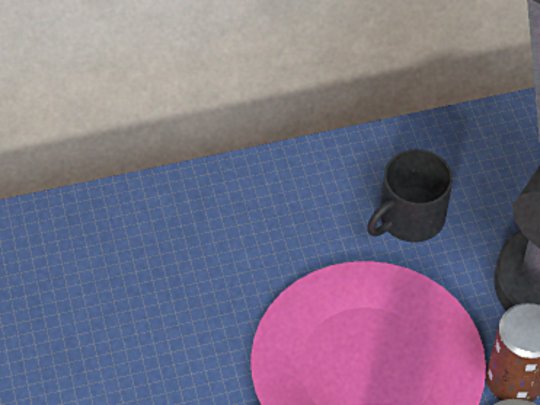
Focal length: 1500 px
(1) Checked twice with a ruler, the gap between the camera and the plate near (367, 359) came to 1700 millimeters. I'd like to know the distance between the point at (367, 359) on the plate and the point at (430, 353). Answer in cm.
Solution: approximately 7 centimeters
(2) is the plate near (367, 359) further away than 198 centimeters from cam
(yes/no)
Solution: no
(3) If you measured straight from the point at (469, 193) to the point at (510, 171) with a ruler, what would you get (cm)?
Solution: approximately 6 centimeters
